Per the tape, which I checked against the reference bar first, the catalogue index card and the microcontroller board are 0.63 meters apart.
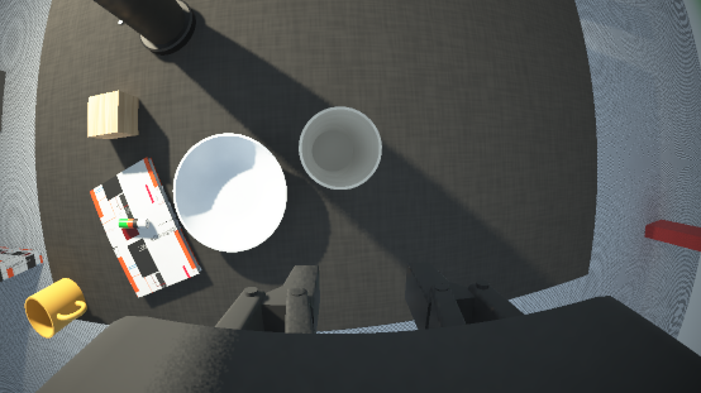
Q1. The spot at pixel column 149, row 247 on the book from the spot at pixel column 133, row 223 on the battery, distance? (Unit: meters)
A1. Approx. 0.044 meters.

